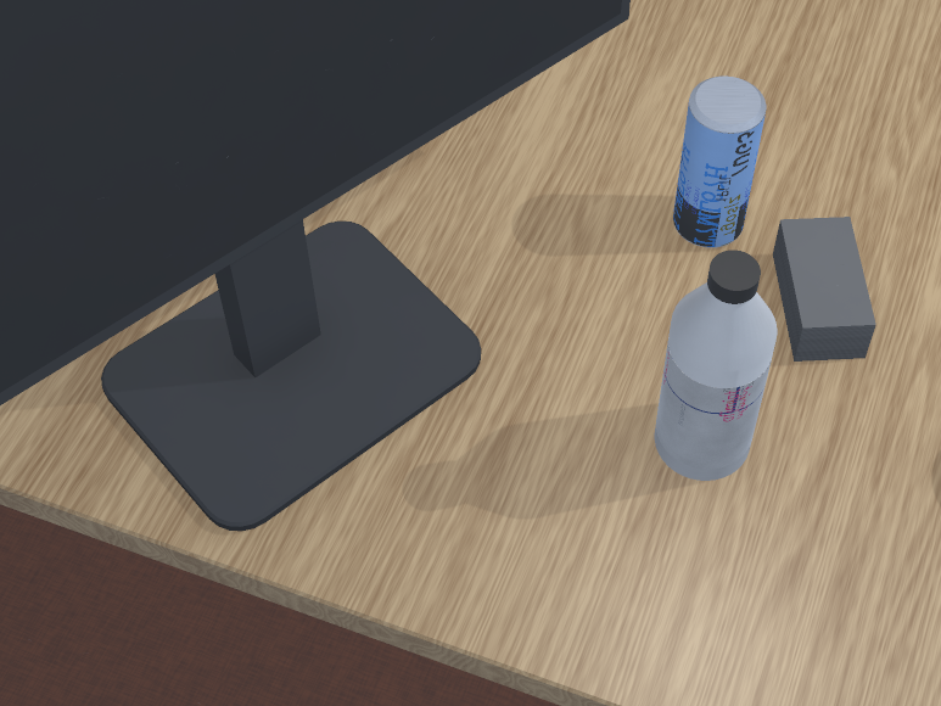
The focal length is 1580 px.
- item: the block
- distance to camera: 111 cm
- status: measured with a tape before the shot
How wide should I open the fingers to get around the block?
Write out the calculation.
Distance: about 111.0 cm (as stated)
Edges: (782, 296), (864, 280)
Size in the image = sqrt((864 - 782)^2 + (296 - 280)^2) = 84 px
Actual size = distance * size in the image / focal length = 111.0 * 84 / 1580 = 5.9 cm
